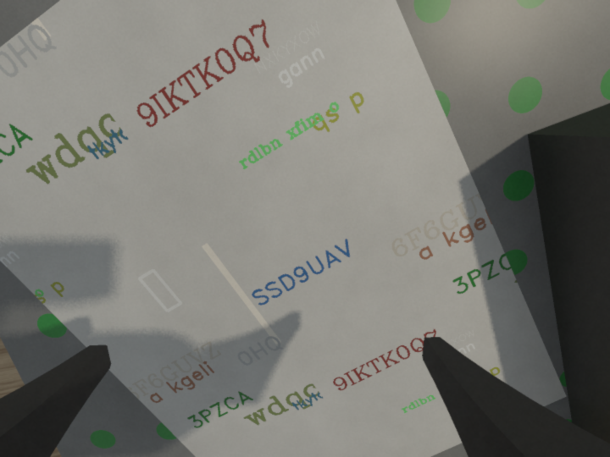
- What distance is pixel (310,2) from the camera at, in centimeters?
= 12.4
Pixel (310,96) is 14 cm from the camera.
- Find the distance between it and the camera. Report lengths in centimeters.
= 14
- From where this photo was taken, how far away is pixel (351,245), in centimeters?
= 16.2
